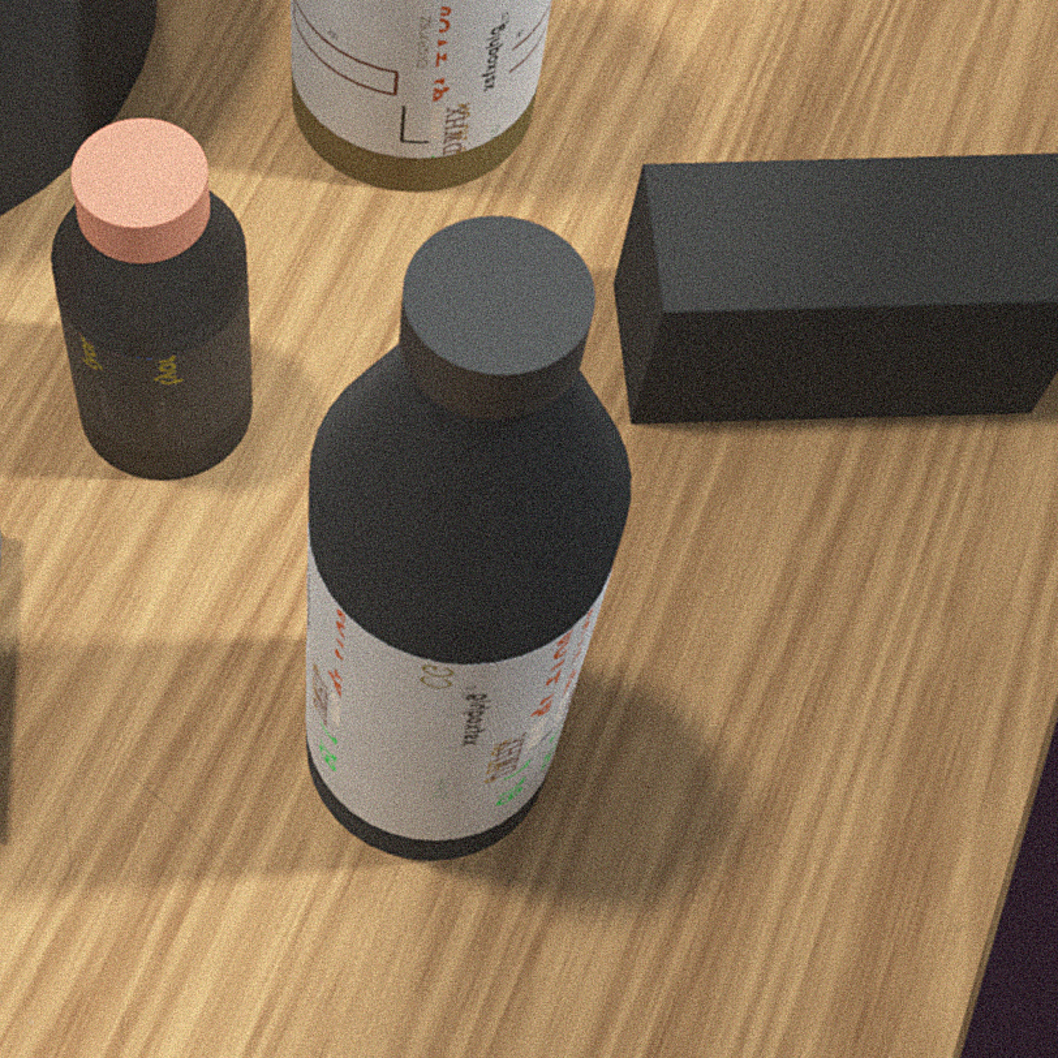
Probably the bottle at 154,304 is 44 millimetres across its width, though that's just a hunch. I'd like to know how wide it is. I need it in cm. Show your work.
Distance from the camera ≈ 45.2 cm
Endpoints: (61, 315), (248, 283)
Size in pixels = √((248 − 61)² + (315 − 283)²) = 190 px
Focal length ≈ 1950 px
Actual size = distance from the camera × size in pixels / focal length = 45.2 × 190 / 1950 = 4.4 cm
